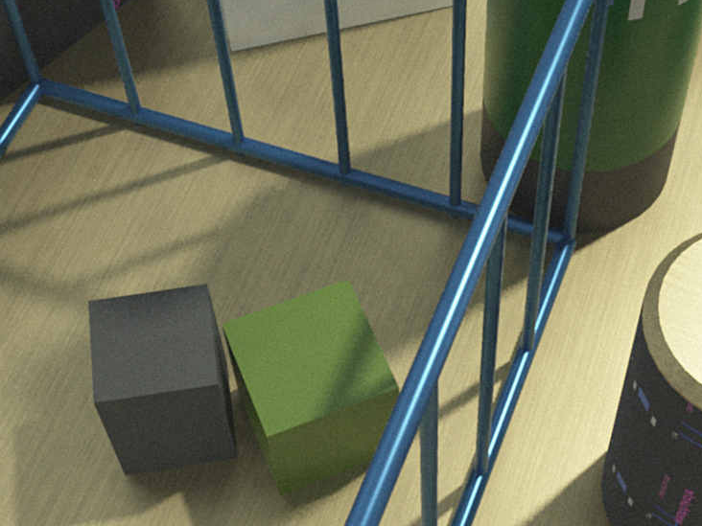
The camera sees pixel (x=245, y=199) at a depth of 56.3 centimetres.
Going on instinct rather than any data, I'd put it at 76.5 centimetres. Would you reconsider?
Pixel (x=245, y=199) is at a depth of 56.3 centimetres.
